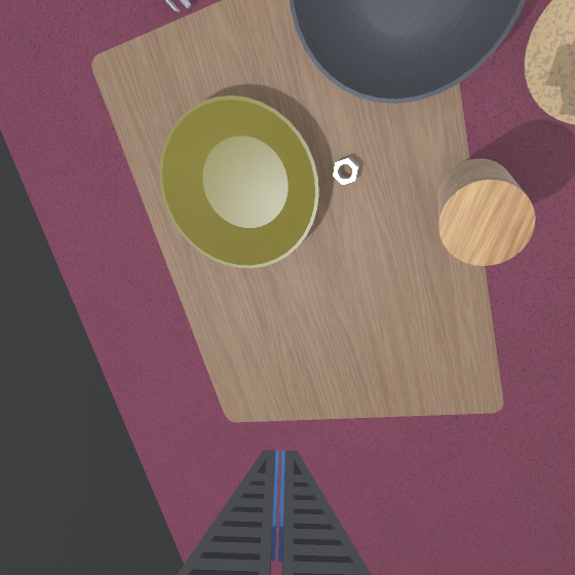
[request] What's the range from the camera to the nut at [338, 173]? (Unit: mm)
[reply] 378 mm.
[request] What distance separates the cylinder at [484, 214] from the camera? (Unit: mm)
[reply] 283 mm.
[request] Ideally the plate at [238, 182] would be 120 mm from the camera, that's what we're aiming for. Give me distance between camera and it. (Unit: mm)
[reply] 412 mm.
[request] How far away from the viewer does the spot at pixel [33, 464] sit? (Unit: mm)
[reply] 645 mm.
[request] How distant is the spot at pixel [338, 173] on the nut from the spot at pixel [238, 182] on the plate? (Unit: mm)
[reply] 93 mm.
